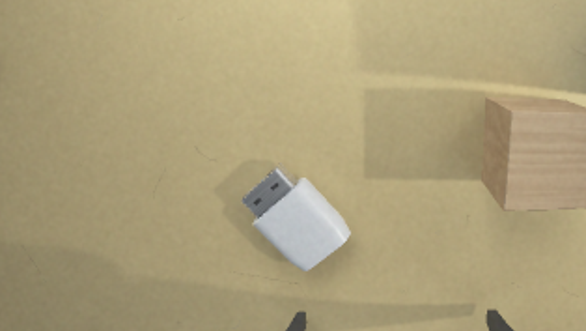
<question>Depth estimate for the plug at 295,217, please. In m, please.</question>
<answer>Approx. 0.146 meters.</answer>
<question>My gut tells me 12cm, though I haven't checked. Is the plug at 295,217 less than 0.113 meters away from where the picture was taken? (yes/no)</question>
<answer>No.</answer>
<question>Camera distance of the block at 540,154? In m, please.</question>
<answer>Approx. 0.109 meters.</answer>
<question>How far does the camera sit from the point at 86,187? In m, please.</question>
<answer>Approx. 0.172 meters.</answer>
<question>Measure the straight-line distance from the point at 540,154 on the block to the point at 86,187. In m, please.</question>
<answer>Approx. 0.168 meters.</answer>
